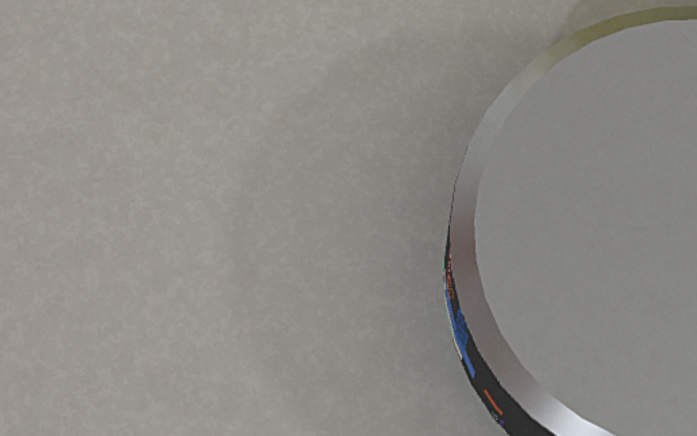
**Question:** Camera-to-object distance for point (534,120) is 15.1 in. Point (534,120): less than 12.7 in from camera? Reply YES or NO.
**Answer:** NO

